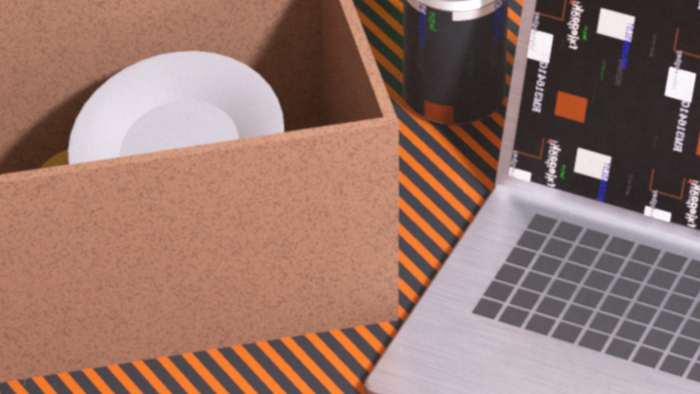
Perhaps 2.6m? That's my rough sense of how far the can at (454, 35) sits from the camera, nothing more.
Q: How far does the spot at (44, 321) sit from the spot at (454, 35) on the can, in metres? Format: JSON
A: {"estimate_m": 0.38}
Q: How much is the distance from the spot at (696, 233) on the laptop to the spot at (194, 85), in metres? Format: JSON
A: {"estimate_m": 0.36}
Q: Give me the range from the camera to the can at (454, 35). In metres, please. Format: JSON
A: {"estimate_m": 2.49}
